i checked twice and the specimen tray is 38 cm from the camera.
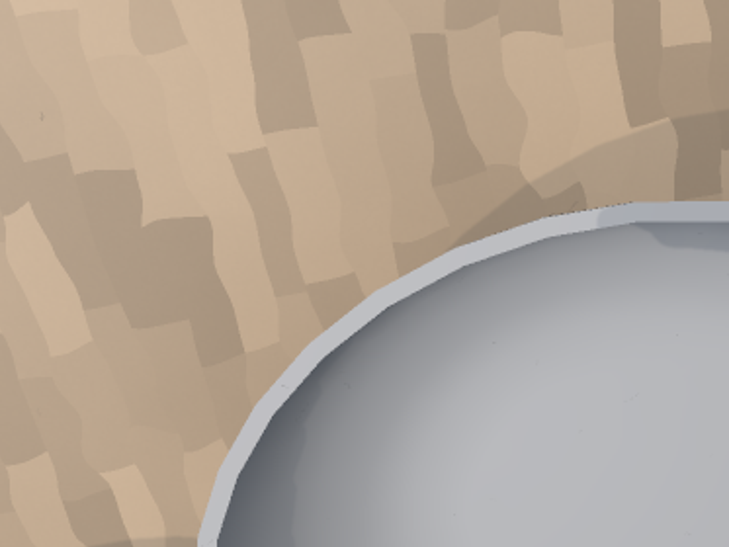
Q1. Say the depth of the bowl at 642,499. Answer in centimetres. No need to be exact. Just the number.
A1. 21

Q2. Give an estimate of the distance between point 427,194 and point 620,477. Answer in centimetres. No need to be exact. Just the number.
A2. 7

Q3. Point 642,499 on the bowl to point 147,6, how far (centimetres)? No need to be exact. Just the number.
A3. 12

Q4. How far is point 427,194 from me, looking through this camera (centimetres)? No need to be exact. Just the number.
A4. 19

